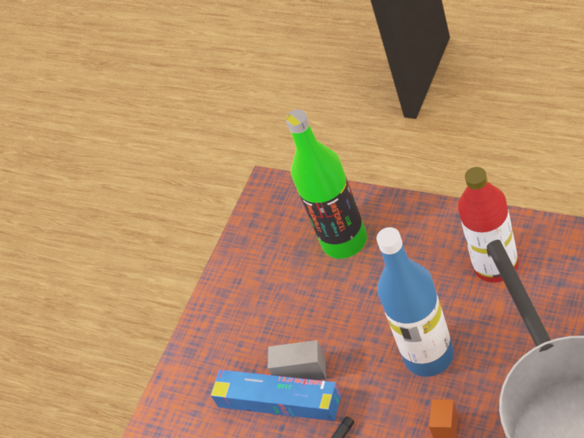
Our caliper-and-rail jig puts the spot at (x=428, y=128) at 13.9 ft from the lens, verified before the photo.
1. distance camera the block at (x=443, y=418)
~7.1 ft
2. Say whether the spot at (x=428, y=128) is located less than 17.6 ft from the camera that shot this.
Yes
